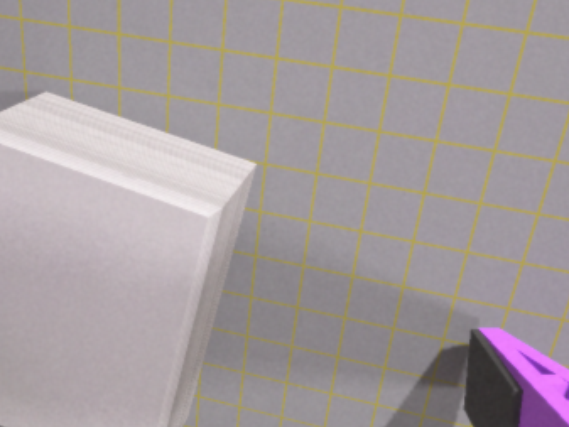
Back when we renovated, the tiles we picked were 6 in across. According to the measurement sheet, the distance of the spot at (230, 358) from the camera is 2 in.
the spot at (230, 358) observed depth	2 in
